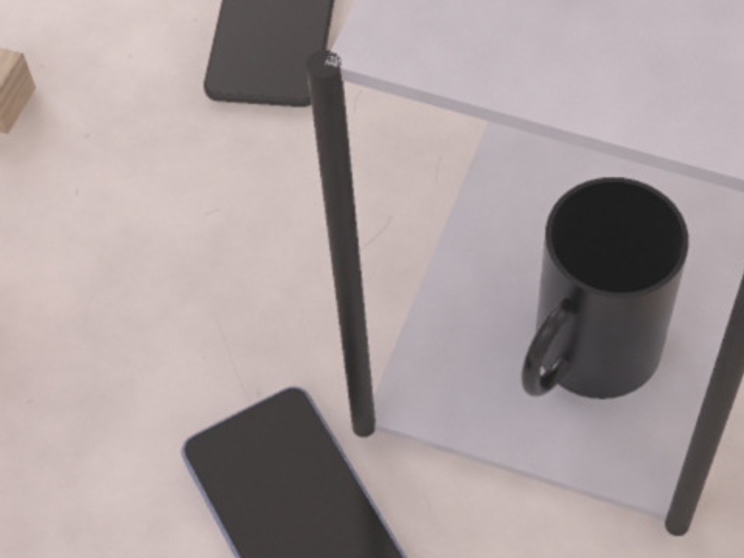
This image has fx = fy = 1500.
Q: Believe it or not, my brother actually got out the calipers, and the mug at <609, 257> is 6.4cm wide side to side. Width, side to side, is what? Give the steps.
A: Physical size: about 6.4 cm, as given
So the width is 6.4 cm.
